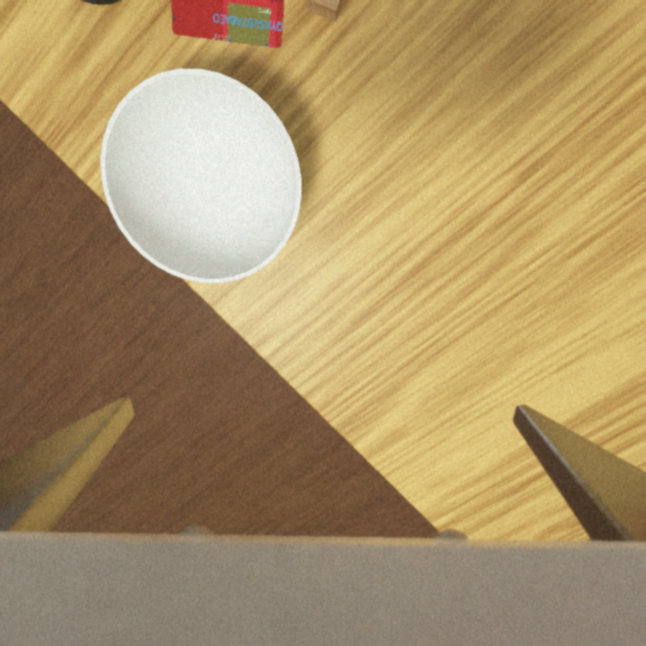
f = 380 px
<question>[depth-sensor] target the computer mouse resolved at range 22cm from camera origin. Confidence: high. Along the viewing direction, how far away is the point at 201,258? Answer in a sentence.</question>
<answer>The z-distance from the camera to the point at 201,258 is 33.5cm.</answer>
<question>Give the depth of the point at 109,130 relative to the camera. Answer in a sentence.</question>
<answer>In camera coordinates, the point at 109,130 has a depth of 27.5cm.</answer>
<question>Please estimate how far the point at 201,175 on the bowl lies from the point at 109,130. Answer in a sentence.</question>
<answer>As the crow flies, the point at 201,175 on the bowl to the point at 109,130 is 7.7cm.</answer>
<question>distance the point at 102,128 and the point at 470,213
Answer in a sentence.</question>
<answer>From the point at 102,128 to the point at 470,213 it is 32.8cm.</answer>
